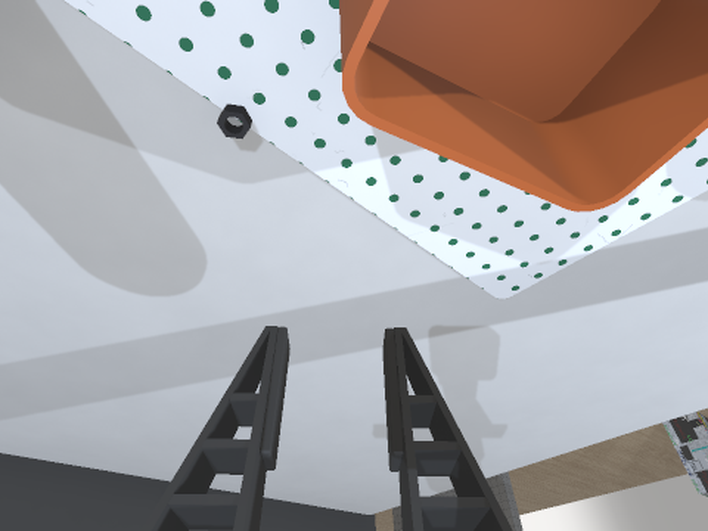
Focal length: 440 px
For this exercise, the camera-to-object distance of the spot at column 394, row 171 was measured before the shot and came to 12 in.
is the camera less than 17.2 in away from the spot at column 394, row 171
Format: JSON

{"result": true}

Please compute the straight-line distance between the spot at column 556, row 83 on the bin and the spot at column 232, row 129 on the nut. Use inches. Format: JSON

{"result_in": 7.7}

